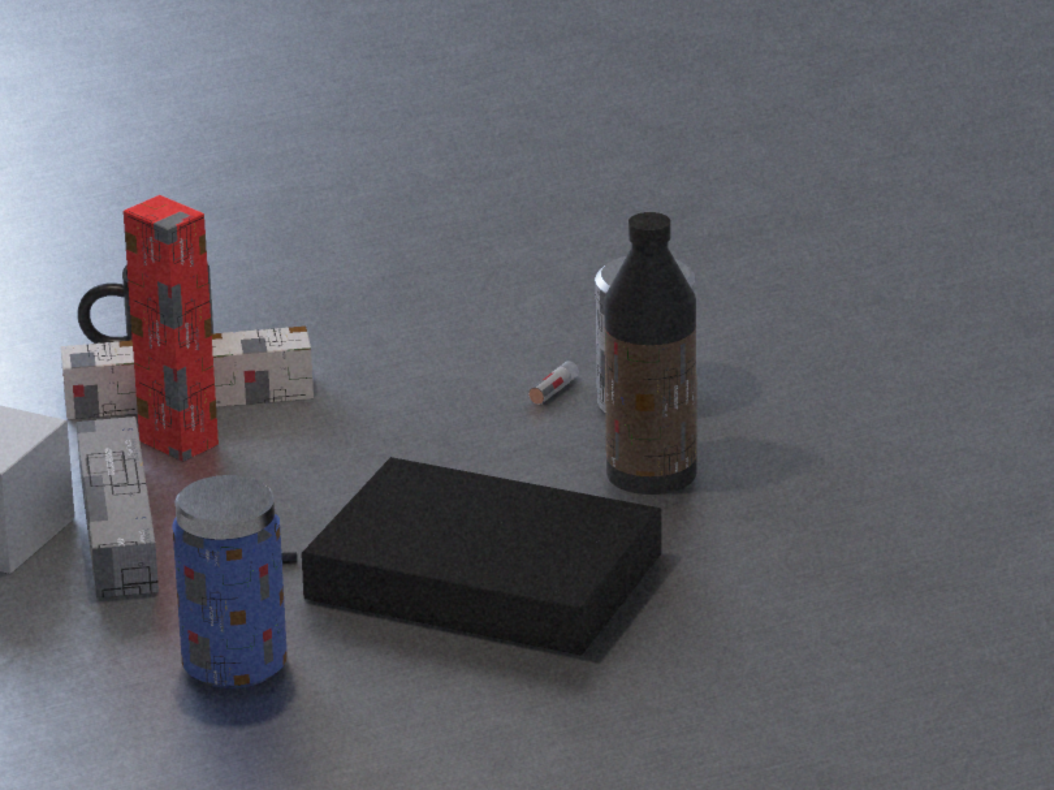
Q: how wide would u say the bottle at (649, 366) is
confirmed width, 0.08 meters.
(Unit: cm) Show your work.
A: True size = 8.0 cm (from the question)
So the width is 8.0 cm.
